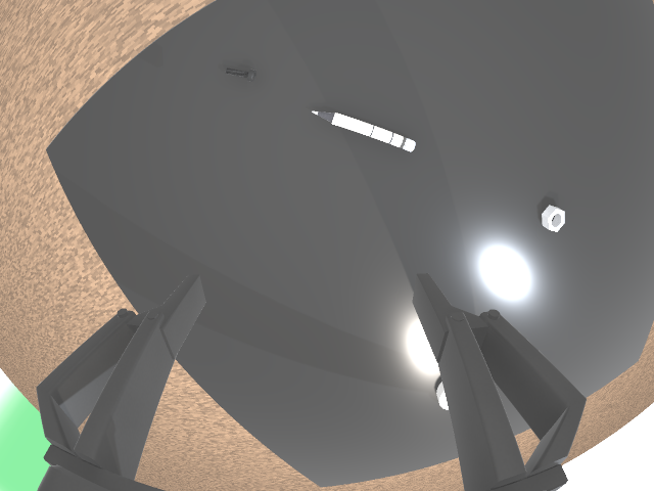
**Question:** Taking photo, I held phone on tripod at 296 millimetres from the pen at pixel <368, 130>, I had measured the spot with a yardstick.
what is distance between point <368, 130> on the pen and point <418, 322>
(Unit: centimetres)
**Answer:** 27.8 centimeters

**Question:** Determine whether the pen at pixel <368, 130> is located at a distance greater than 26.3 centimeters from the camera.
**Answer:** yep

